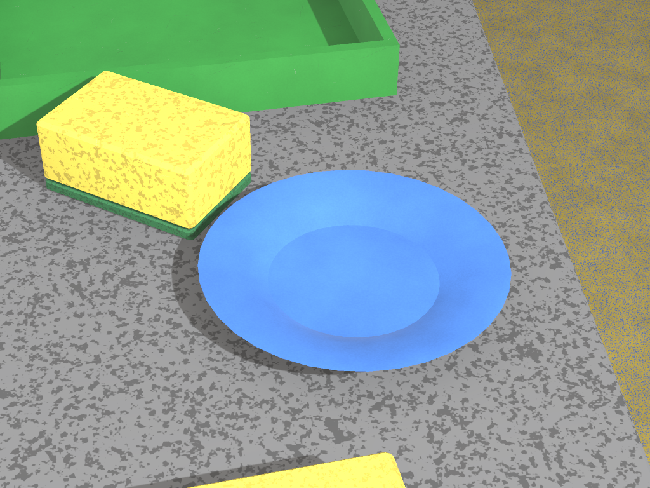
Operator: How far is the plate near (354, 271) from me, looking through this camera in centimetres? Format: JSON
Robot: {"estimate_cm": 55.2}
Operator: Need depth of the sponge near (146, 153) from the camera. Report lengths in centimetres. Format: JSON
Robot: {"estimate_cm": 55.8}
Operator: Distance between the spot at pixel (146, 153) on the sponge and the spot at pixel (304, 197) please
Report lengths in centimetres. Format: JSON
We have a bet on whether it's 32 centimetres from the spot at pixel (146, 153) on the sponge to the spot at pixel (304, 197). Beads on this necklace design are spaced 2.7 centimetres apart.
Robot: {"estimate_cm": 7.9}
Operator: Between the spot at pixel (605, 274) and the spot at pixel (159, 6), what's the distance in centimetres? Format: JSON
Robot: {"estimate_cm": 124.4}
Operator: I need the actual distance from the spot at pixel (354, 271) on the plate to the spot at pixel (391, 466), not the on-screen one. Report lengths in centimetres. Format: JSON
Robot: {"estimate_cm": 14.1}
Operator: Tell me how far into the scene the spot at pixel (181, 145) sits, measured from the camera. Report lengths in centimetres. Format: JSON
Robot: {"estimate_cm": 56.3}
